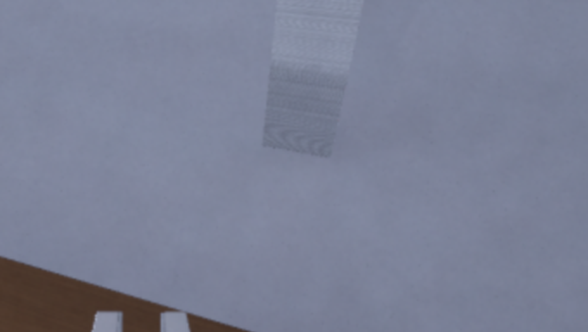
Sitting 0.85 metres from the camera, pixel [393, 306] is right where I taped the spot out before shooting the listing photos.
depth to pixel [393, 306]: 0.85 metres.
